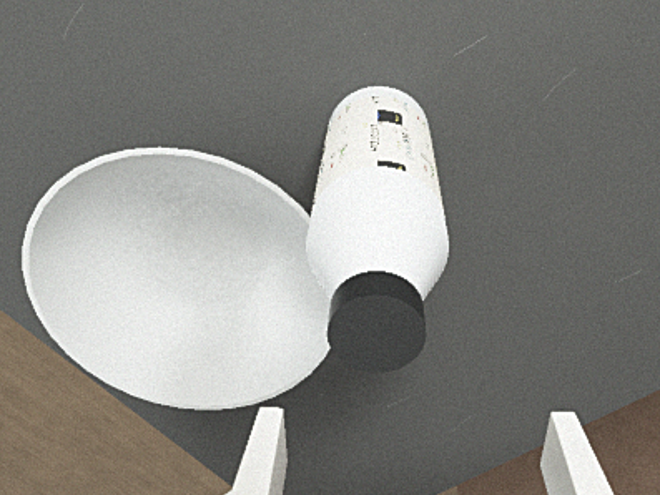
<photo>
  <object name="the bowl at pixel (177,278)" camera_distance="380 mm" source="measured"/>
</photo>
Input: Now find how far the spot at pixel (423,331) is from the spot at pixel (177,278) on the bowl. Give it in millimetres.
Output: 221 mm
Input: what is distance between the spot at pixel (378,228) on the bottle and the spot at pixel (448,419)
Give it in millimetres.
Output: 259 mm
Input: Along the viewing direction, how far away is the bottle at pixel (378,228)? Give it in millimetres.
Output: 211 mm
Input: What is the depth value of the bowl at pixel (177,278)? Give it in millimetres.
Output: 380 mm
